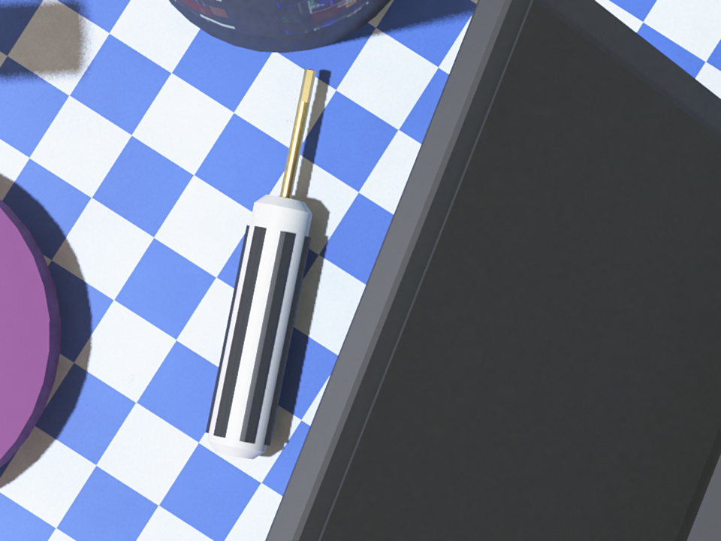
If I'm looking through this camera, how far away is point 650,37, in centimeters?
70.4
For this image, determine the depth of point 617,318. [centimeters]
60.1
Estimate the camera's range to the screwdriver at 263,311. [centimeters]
68.4
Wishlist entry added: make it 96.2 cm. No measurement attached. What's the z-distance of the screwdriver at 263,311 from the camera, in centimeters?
68.4
